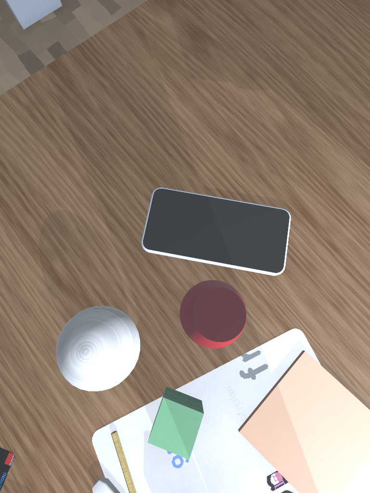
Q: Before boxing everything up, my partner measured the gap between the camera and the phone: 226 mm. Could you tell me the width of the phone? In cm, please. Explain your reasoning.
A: Depth ≈ 22.6 cm (from the question)
Opposite edges: (211, 264), (223, 197)
Size in pixels = √((223 - 211)² + (264 - 197)²) = 68 px
Focal length ≈ 290 px
Actual size = depth · size in pixels / focal length = 22.6 · 68 / 290 = 5.3 cm
